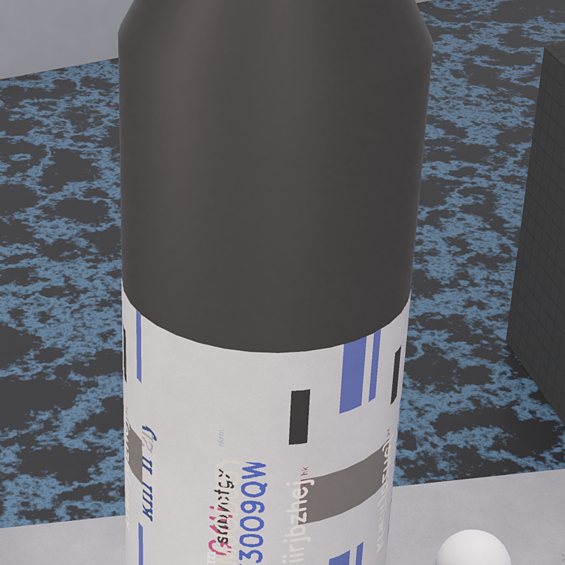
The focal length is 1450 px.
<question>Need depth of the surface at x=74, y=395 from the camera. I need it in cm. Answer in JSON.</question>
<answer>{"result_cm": 210.6}</answer>
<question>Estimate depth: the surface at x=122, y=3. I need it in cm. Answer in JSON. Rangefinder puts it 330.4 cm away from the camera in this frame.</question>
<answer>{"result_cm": 330.4}</answer>
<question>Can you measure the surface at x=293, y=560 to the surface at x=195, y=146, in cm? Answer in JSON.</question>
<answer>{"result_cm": 13.8}</answer>
